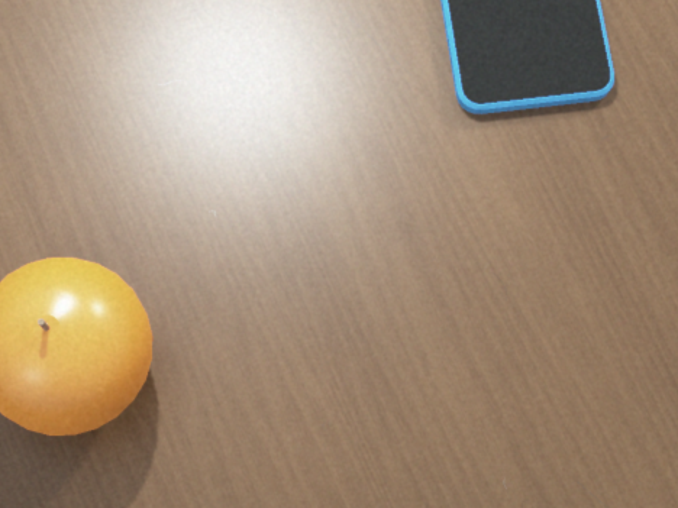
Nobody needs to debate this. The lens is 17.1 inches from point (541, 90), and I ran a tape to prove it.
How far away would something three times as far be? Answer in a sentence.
That comes to 51.3 inches.
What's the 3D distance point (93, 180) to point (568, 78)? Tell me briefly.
Straight line: 6.5 inches.
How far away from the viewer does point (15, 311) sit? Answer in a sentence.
That's 14.4 inches.
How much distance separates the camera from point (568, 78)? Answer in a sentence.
That's 17.2 inches.
